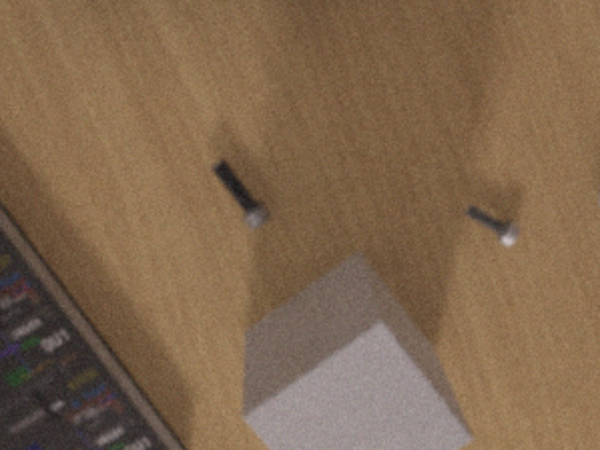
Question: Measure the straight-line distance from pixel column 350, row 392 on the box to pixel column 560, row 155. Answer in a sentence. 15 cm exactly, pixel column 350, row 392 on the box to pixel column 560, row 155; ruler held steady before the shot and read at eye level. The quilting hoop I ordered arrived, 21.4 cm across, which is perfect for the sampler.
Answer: Pixel column 350, row 392 on the box and pixel column 560, row 155 are 15 cm apart.

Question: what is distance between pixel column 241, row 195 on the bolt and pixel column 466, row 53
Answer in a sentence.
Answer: The straight-line distance between pixel column 241, row 195 on the bolt and pixel column 466, row 53 is 11.2 cm.

